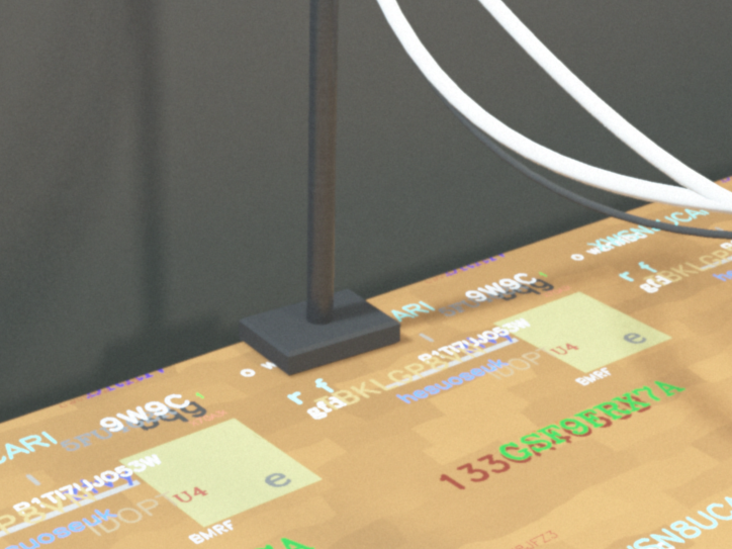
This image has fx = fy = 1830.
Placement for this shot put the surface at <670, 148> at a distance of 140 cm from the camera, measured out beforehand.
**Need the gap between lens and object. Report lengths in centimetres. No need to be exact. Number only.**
140

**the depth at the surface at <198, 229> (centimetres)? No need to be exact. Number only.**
113

